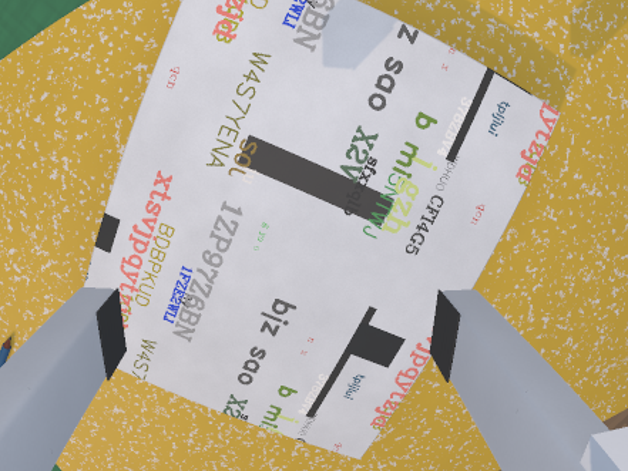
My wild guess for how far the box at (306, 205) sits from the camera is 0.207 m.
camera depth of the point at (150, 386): 0.298 m
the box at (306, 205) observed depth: 0.232 m
